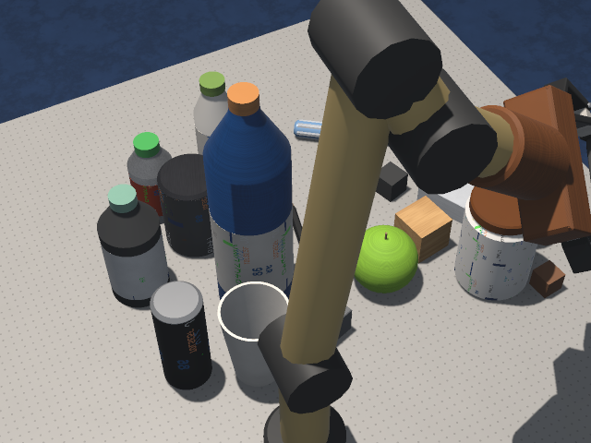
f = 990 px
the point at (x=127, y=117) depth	1351 mm
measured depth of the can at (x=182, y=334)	986 mm
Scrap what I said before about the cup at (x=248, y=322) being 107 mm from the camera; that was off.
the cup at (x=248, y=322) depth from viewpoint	1072 mm
